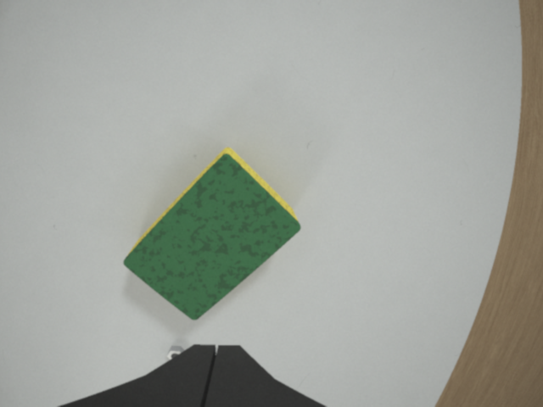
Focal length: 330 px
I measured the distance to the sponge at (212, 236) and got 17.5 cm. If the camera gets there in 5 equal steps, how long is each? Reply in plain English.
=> That would be 3.5 cm.
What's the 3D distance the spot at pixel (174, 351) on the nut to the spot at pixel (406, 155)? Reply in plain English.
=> The spot at pixel (174, 351) on the nut and the spot at pixel (406, 155) are 21.8 cm apart.
